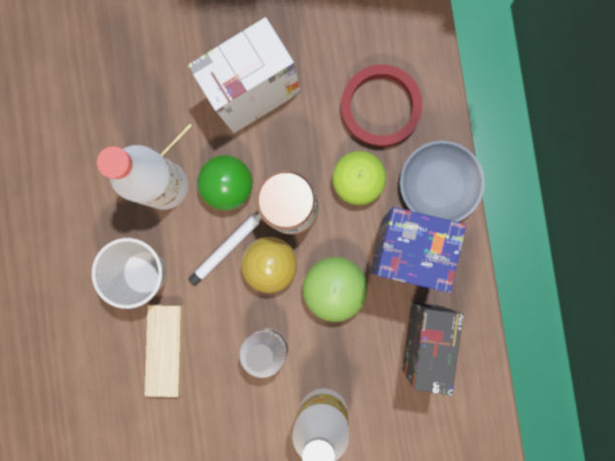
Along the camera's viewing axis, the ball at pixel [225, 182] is 965 mm out.
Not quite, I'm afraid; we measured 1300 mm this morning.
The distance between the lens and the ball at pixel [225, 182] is 1300 mm.
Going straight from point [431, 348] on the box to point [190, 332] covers 438 mm.
